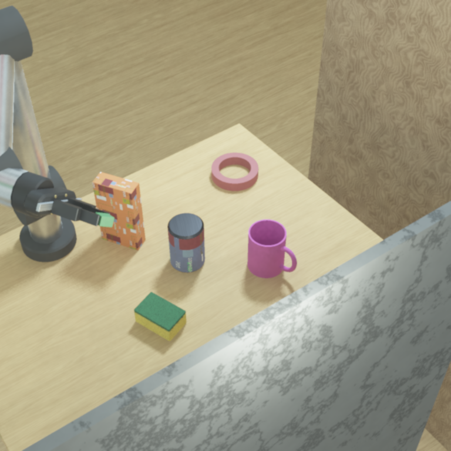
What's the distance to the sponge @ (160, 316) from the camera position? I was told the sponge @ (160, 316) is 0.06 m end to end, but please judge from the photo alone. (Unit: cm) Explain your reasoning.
Real span ≈ 9.4 cm
Edges: (139, 303), (180, 328)
Span in pixels = sqrt((180 - 139)^2 + (328 - 303)^2) = 48 px
Focal length ≈ 730 px
Depth = focal length * real span / span in pixels = 730 * 9.4 / 48 = 143.0 cm
